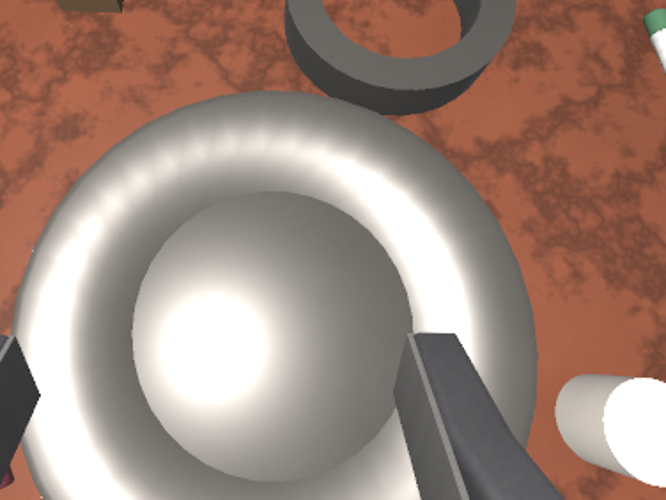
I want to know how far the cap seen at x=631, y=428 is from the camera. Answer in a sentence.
It's 188 millimetres away.
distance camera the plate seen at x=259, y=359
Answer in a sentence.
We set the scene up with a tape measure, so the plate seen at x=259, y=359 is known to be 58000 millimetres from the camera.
About 196 millimetres, going by the photo. Is 58000 millimetres a typo?
